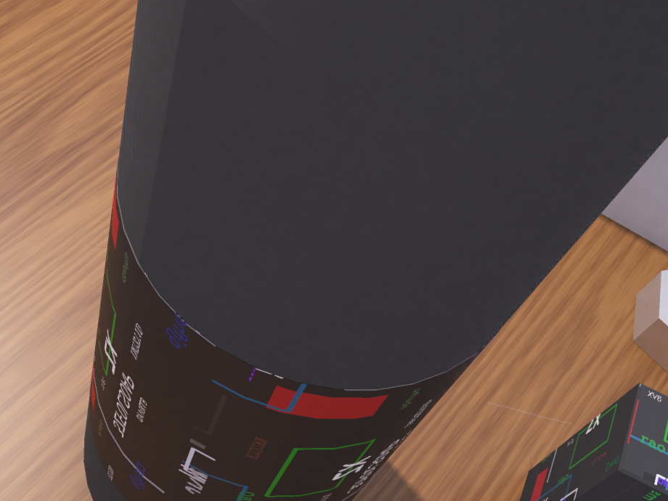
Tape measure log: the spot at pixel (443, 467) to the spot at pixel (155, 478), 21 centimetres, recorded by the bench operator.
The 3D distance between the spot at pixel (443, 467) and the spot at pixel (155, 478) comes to 21 centimetres.
